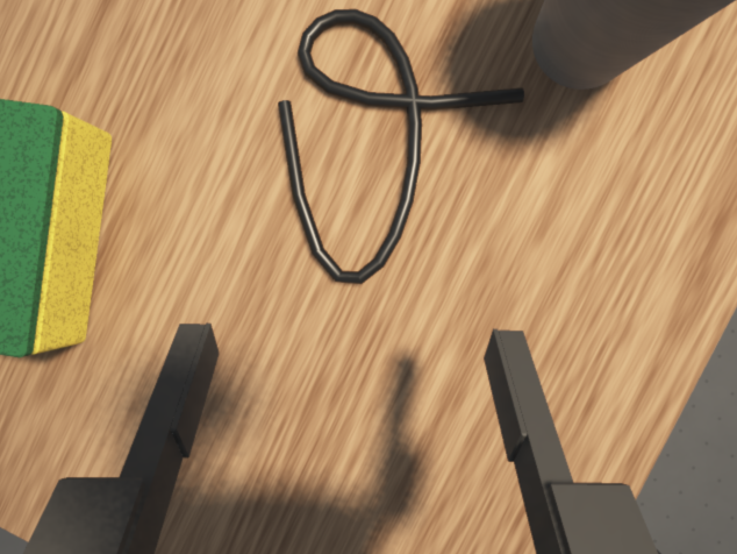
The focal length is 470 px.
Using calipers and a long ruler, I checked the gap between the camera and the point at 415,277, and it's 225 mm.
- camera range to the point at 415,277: 225 mm
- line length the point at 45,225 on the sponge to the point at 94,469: 125 mm
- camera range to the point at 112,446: 235 mm
